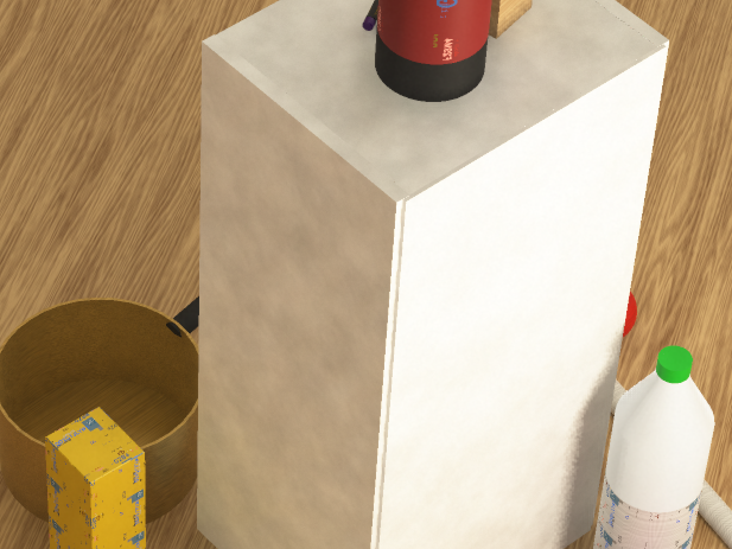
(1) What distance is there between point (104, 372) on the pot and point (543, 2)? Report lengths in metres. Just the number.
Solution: 0.72
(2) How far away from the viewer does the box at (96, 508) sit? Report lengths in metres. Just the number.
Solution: 2.73
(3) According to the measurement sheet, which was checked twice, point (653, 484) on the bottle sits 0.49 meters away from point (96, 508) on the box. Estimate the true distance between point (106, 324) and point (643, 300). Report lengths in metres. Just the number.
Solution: 0.56
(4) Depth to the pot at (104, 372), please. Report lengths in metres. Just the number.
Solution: 3.01
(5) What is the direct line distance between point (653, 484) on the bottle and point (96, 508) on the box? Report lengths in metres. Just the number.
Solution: 0.49
